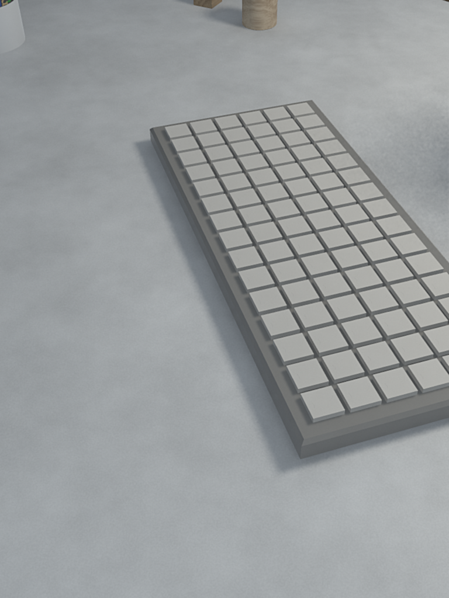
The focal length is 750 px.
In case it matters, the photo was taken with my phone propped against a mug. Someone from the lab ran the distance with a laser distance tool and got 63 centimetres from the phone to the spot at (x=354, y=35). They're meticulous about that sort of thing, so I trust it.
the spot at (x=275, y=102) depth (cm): 54.8
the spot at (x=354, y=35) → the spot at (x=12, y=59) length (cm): 28.2
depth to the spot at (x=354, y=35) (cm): 63
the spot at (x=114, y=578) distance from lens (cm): 28.2
